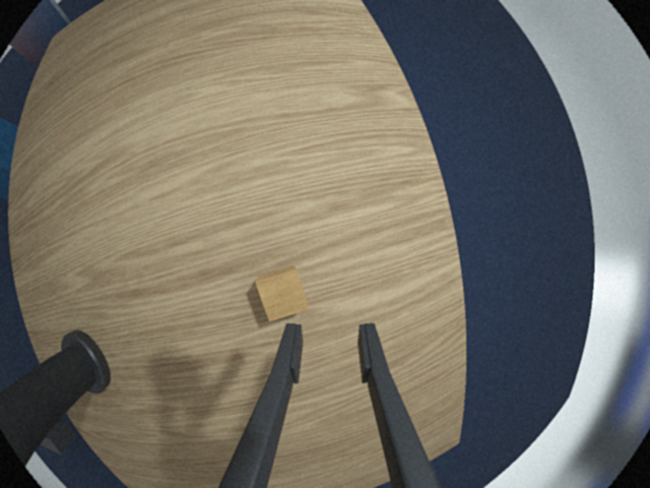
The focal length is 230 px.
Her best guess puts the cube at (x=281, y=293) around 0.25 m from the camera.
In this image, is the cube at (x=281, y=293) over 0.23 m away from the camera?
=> no
